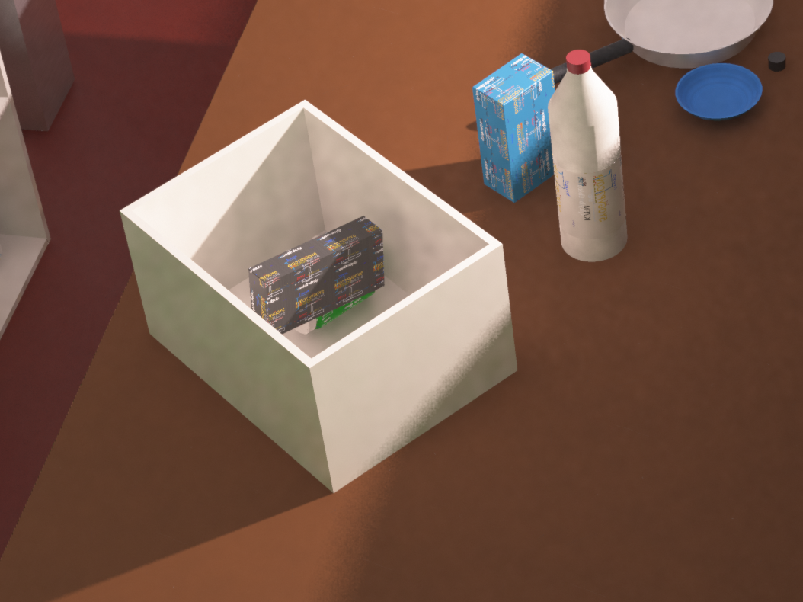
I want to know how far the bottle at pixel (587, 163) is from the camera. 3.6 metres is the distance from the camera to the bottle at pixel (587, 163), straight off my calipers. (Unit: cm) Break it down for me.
Distance = 360.0 cm (from the question)
Answer: 360.0 cm
